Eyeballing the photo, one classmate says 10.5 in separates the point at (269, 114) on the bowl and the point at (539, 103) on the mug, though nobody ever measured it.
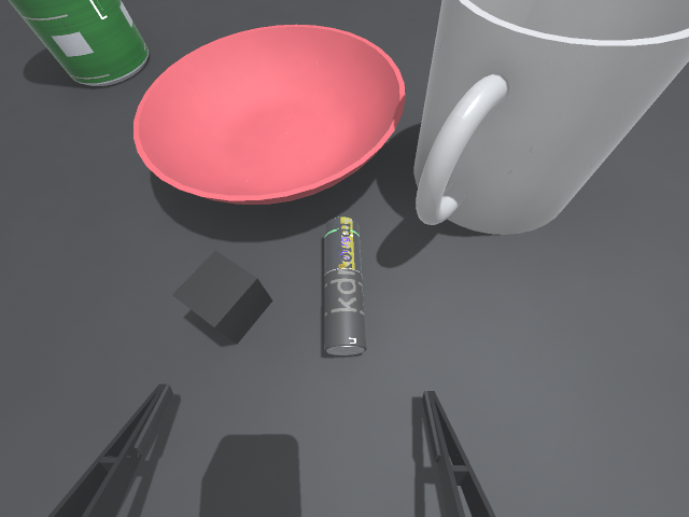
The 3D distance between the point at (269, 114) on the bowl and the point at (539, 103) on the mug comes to 6.9 in.
